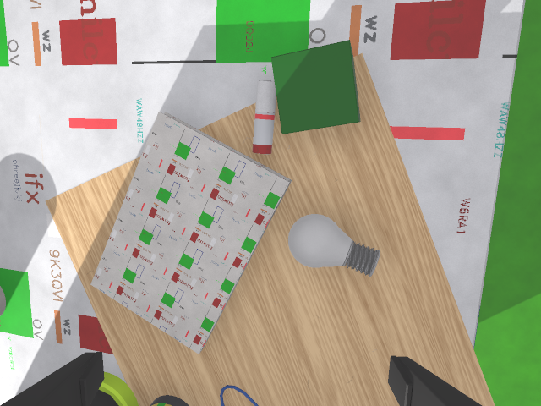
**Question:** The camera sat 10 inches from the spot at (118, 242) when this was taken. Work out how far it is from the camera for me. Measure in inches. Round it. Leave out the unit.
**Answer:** 10

